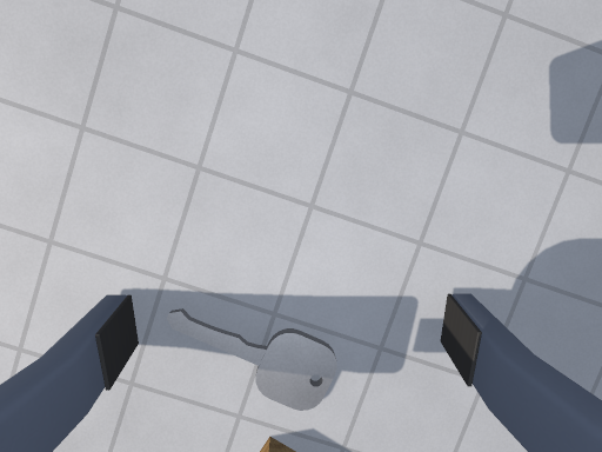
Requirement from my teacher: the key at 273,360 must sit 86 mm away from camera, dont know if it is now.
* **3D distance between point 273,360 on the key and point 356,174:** 63 mm
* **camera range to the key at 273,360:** 117 mm
